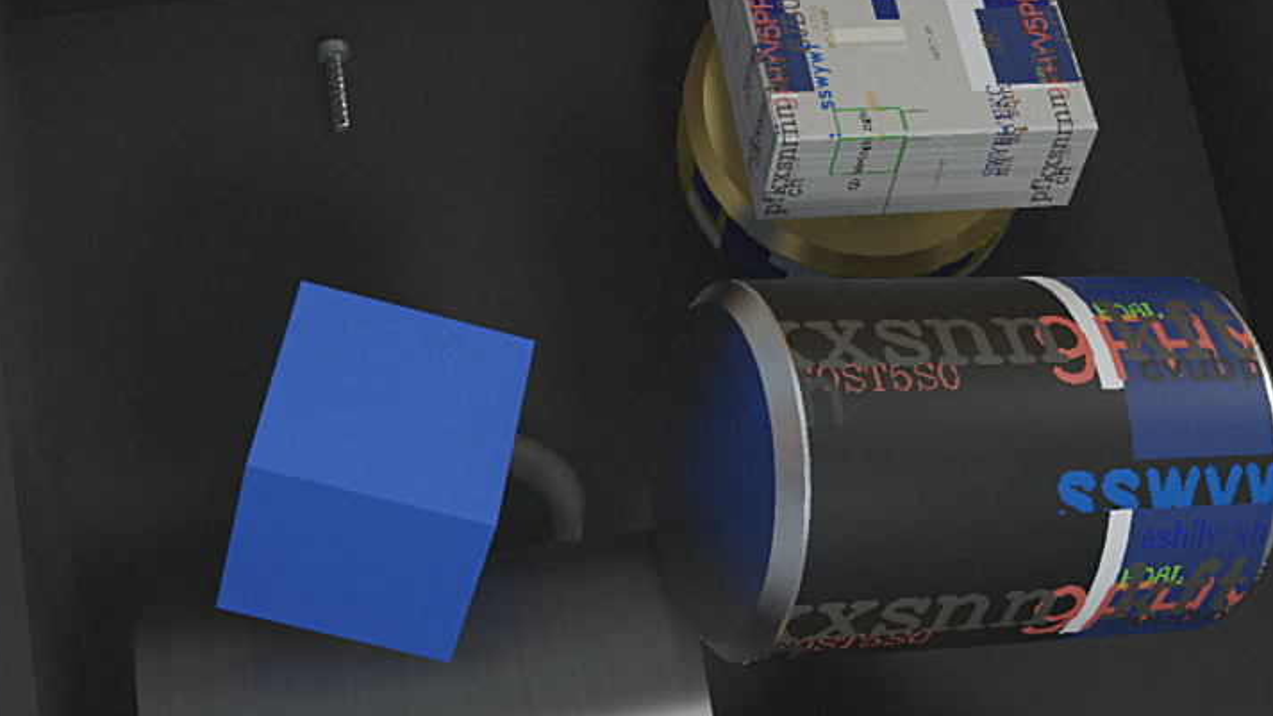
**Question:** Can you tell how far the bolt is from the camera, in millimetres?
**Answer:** 594

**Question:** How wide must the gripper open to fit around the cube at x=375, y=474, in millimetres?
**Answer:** 47

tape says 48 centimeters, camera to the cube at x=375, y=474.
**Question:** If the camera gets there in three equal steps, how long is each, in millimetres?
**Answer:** 160

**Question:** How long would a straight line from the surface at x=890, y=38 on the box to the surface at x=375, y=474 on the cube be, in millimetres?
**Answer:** 162

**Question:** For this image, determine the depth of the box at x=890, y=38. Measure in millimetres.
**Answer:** 560

